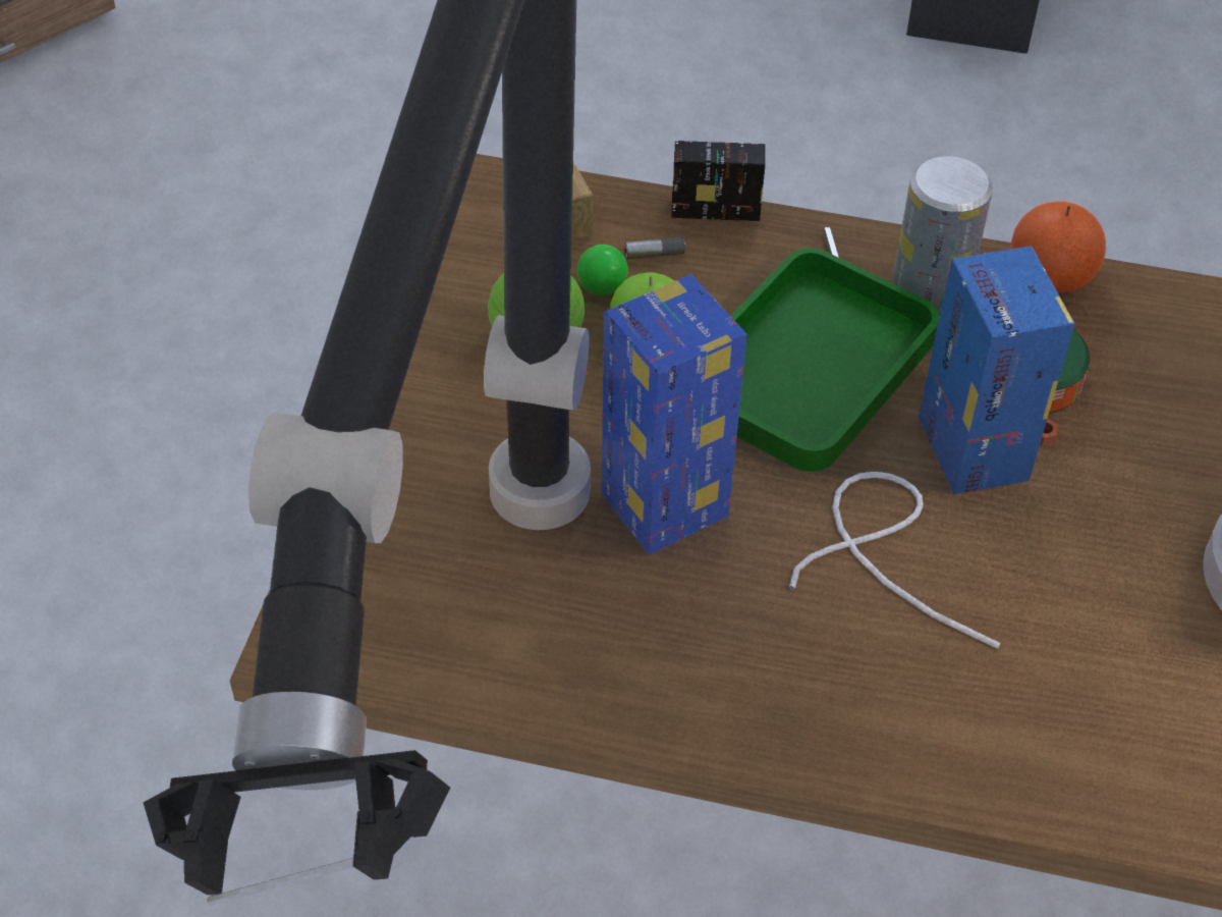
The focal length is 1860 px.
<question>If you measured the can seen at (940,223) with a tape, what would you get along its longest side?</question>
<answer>0.12 m.</answer>
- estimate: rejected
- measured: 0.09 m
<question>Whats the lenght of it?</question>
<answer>0.09 m.</answer>
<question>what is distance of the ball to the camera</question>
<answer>1.17 m.</answer>
